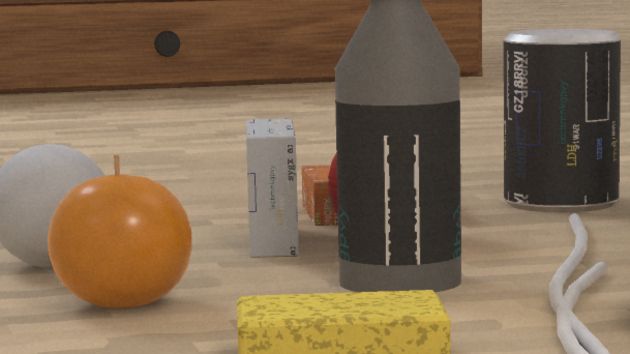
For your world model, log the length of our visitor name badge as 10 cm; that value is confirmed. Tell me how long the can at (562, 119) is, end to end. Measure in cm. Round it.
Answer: Approximately 11 cm.
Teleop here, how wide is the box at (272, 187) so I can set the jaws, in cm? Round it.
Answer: Approximately 3 cm.
